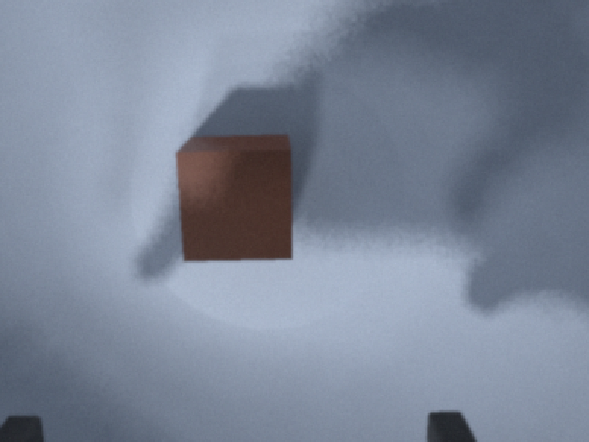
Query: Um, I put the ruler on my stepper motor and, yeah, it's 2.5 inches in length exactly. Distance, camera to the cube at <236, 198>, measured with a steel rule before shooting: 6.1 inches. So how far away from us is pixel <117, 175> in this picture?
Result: Depth: 7.2 inches.
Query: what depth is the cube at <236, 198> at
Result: Depth: 6.1 inches.
